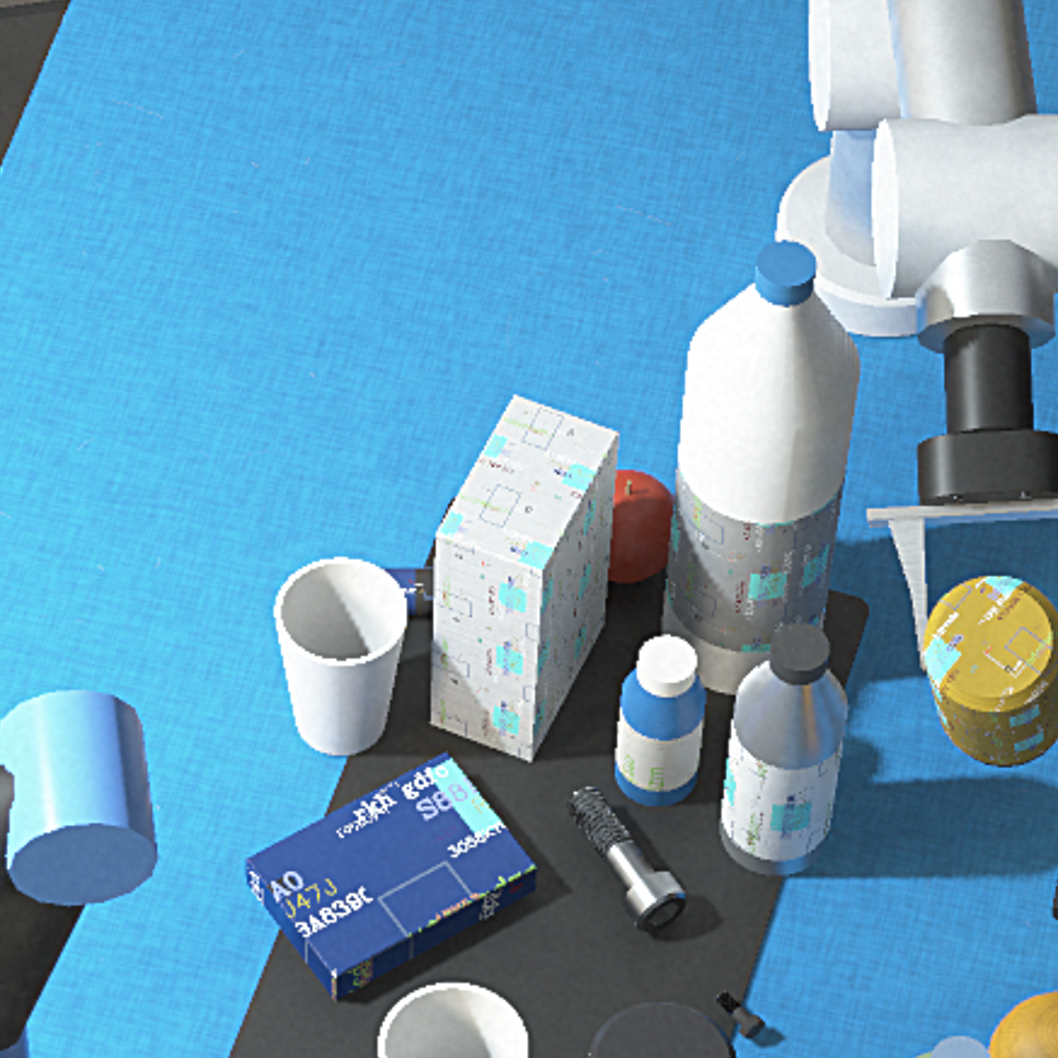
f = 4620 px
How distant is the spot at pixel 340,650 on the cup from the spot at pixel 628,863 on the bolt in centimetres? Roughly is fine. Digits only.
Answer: 20
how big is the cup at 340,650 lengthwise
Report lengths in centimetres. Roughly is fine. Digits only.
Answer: 11
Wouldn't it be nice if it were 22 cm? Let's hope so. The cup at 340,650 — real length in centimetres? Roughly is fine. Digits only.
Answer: 11
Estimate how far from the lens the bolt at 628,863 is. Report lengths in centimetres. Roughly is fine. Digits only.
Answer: 243
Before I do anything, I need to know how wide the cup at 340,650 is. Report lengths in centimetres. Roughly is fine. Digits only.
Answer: 6
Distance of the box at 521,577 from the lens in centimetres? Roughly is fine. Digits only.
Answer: 237
